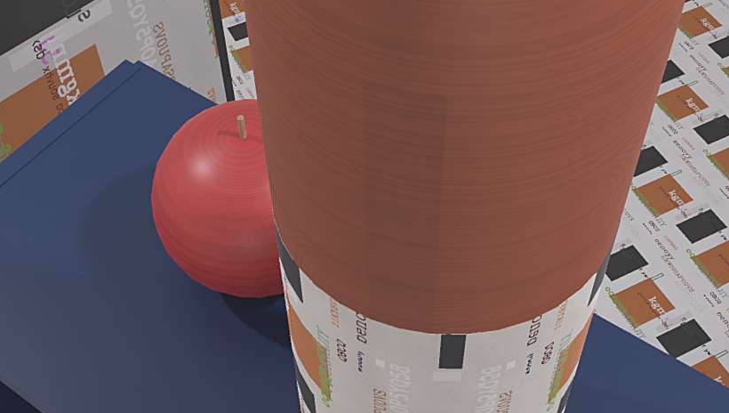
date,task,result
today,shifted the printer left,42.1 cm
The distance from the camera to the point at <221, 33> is 82.2 cm.
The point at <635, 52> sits 17.9 cm from the camera.
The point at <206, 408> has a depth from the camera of 39.6 cm.
